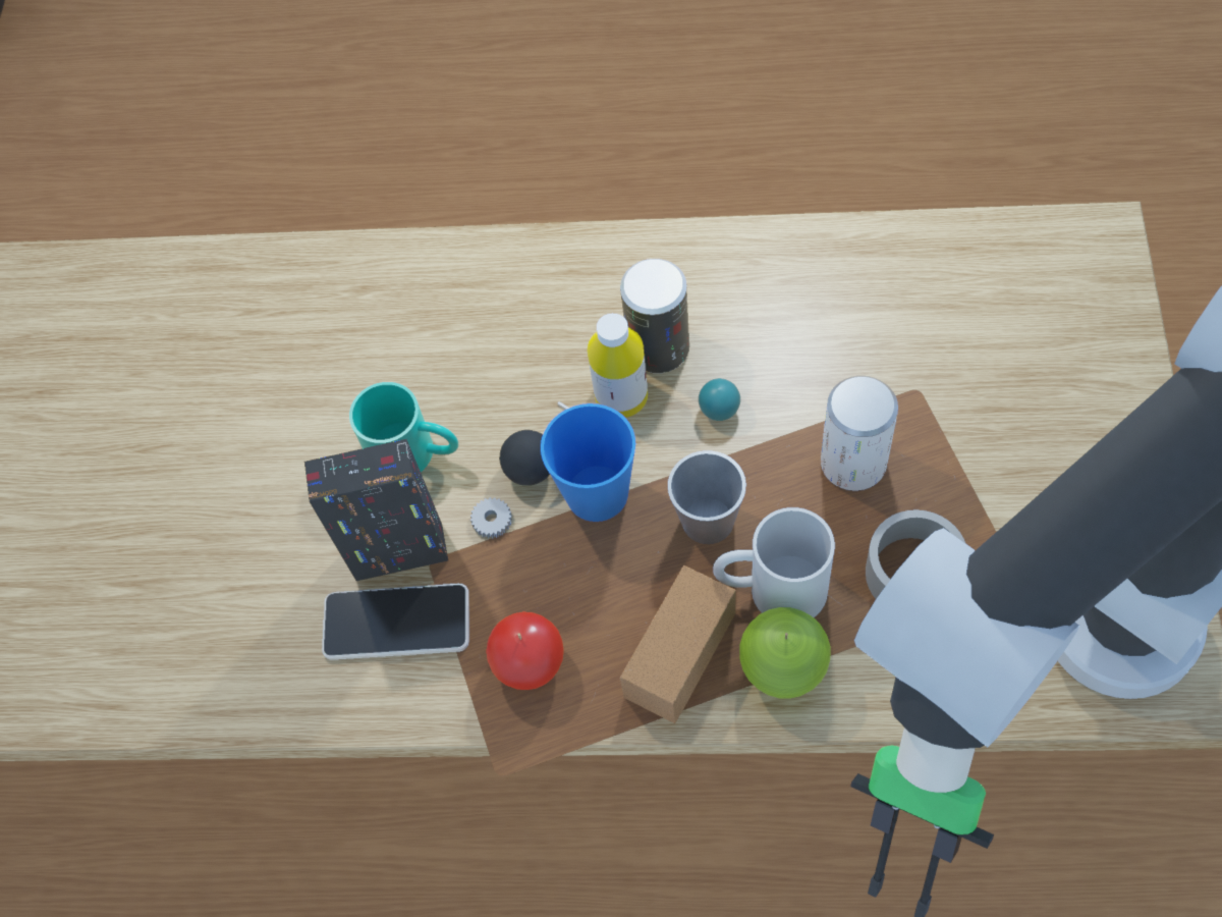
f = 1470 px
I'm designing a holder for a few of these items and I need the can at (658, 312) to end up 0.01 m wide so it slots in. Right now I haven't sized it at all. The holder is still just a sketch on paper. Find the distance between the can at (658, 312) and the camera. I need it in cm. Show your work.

Physical span ≈ 6.2 cm
Edges: (626, 319), (687, 312)
Apparent span = √((687 - 626)² + (319 - 312)²) = 61 px
Depth = focal length × physical span / apparent span = 1470 × 6.2 / 61 = 149.4 cm
